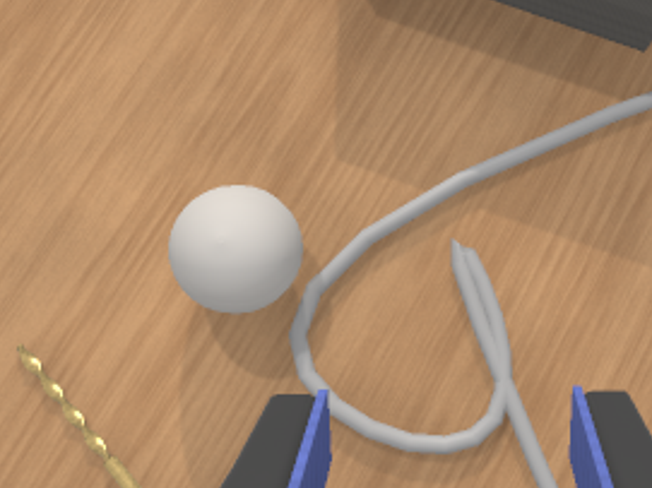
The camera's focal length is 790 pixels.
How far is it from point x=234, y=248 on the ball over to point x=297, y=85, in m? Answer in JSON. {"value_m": 0.052}
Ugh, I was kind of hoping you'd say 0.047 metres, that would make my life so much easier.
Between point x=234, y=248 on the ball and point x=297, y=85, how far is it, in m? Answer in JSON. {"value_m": 0.052}
